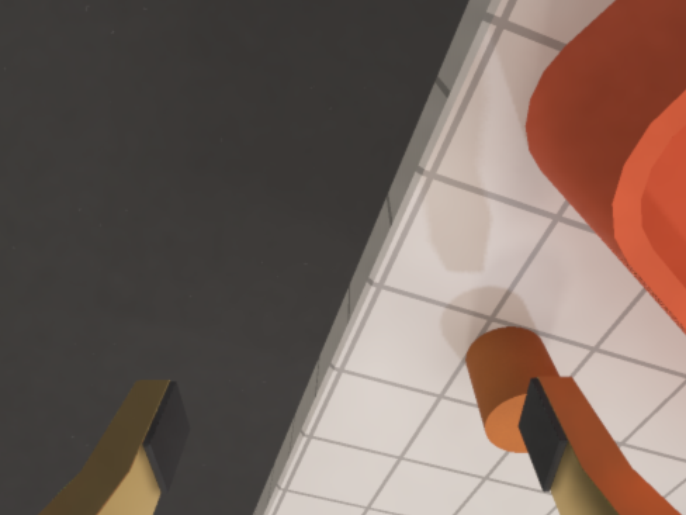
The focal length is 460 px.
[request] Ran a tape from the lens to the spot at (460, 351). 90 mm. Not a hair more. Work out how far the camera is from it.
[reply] 90 mm
